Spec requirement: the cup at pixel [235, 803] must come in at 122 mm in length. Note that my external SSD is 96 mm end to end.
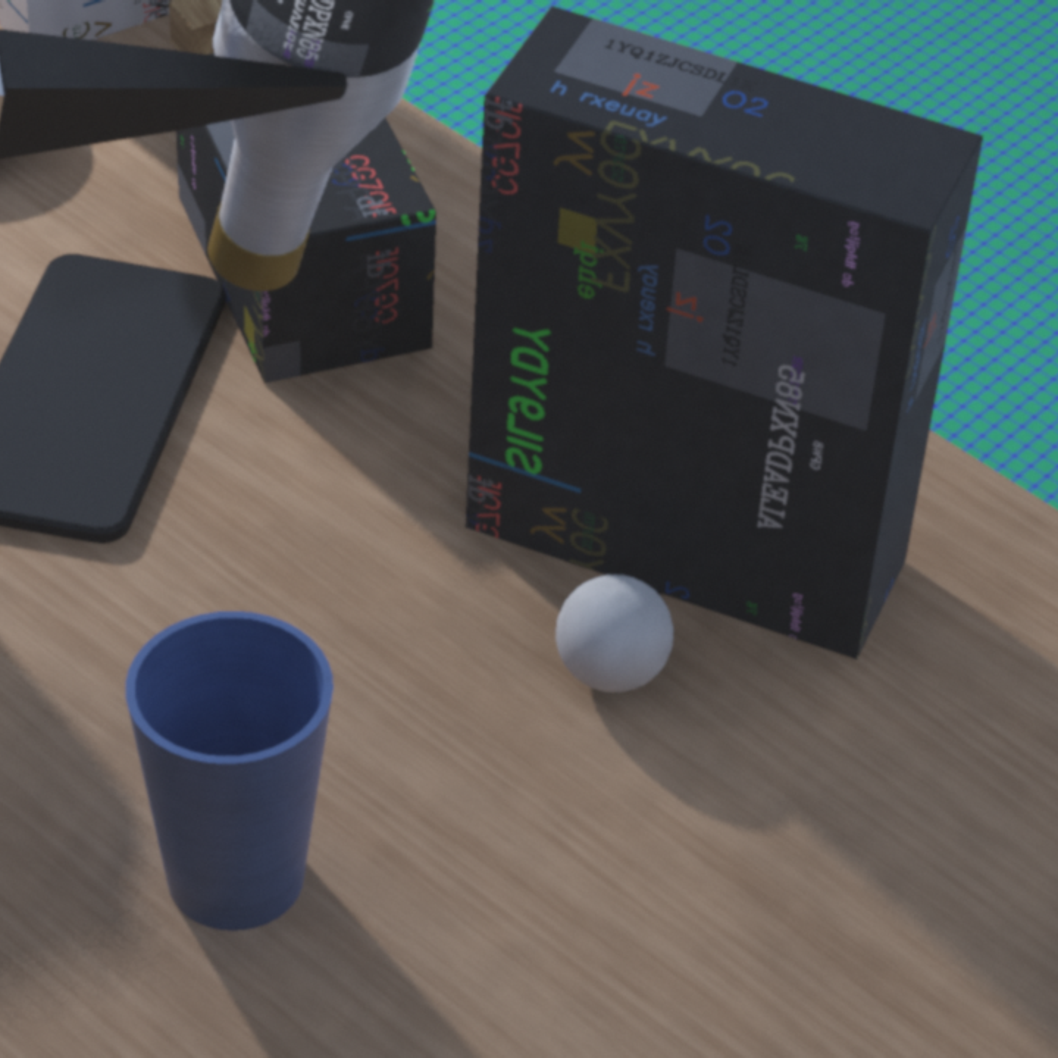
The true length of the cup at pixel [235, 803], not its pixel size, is 109 mm.
